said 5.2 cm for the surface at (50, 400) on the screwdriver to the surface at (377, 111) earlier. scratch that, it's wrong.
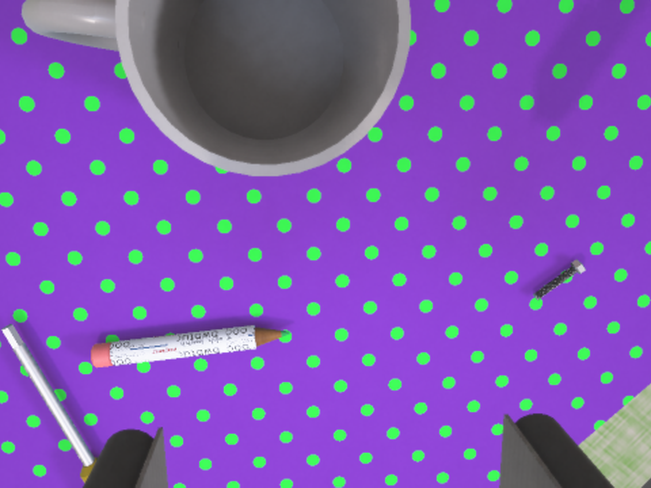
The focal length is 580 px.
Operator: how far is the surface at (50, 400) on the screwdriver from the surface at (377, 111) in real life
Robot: around 20.5 cm
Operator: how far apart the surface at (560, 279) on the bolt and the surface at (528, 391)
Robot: around 6 cm
